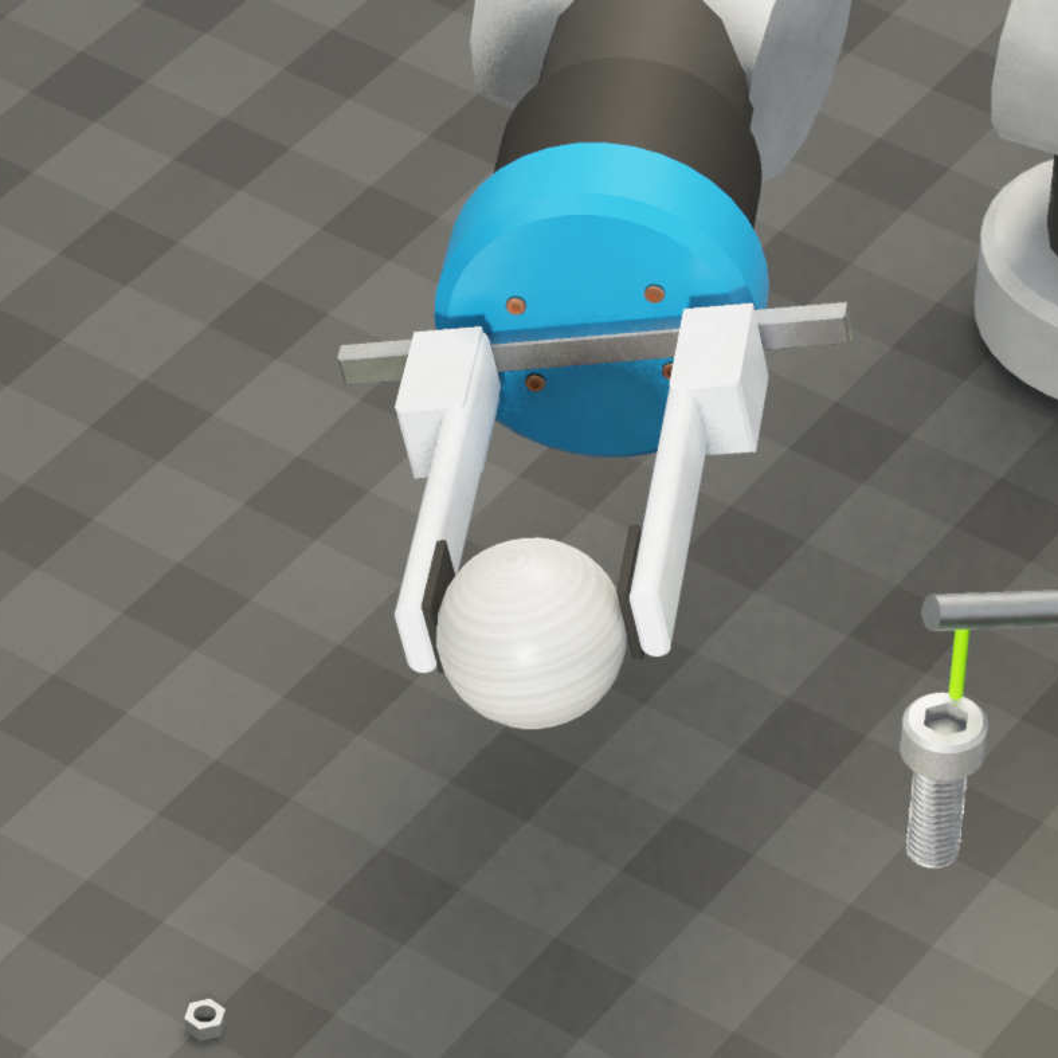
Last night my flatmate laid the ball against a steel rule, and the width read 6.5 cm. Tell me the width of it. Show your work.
True span = 6.5 cm, as given
There's nothing to calculate: the width is 6.5 cm.
